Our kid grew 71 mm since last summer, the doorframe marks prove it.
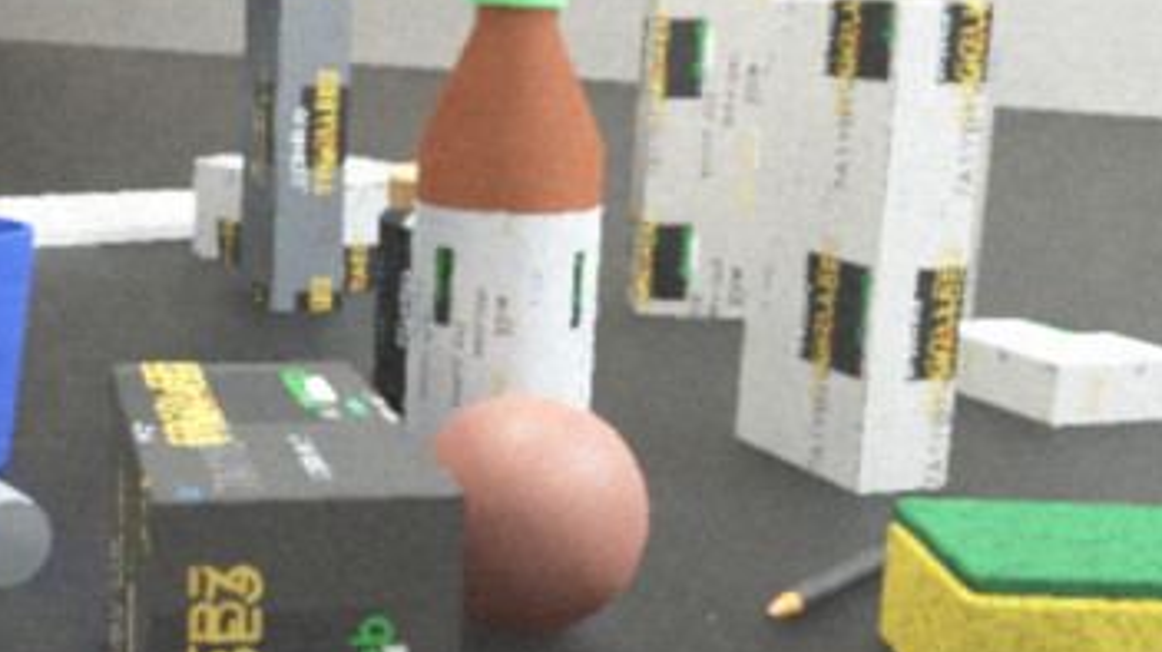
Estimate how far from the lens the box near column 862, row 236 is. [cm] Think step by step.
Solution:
Physical size ≈ 17.5 cm
Opposite edges: (843, 484), (882, 2)
Size in pixels = √((882 - 843)² + (484 - 2)²) = 484 px
Focal length ≈ 1740 px
Depth = focal length · physical size / size in pixels = 1740 · 17.5 / 484 = 62.9 cm
